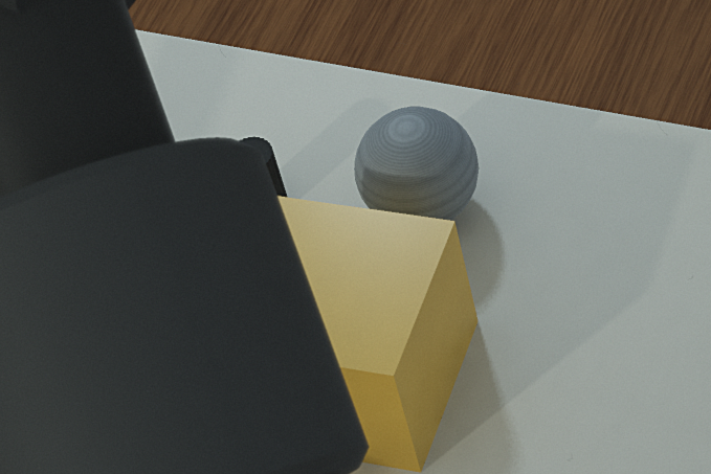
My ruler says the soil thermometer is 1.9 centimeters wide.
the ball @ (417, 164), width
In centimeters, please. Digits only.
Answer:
4.2
